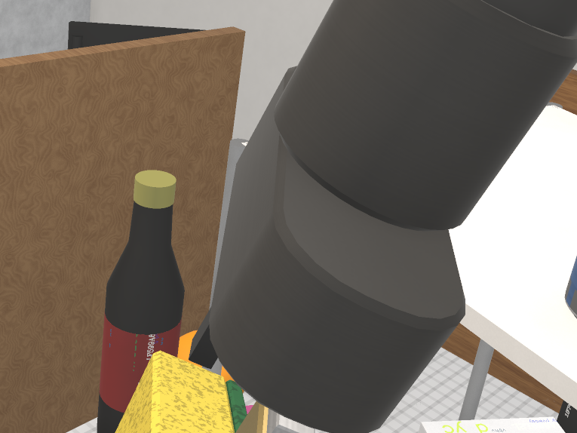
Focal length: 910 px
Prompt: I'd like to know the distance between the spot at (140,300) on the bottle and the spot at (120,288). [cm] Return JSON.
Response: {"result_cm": 1.9}

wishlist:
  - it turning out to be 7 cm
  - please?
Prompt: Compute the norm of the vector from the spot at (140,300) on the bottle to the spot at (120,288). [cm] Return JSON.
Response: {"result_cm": 1.9}

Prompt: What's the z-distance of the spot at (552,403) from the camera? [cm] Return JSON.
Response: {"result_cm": 120}

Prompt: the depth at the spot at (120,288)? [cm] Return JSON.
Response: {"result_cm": 67.8}

